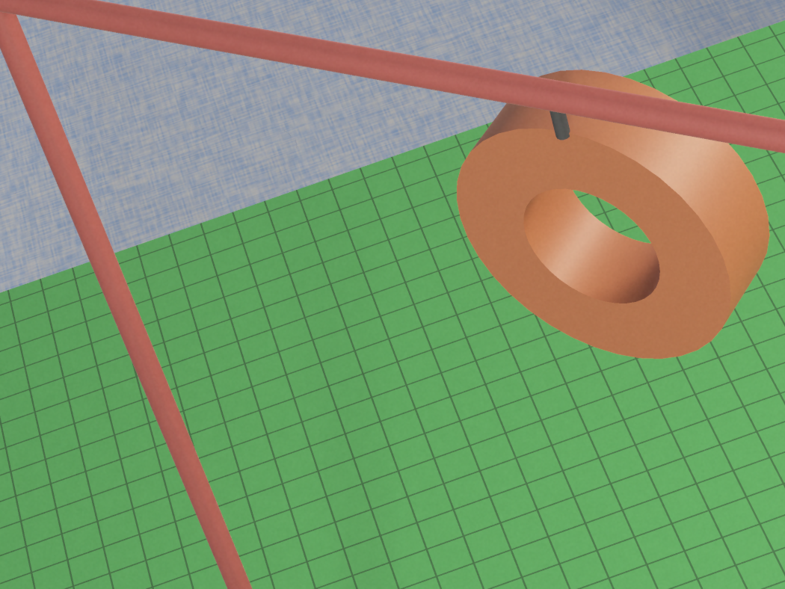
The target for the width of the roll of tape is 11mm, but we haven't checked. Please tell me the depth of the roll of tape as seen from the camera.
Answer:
593mm
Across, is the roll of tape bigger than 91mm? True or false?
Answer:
false
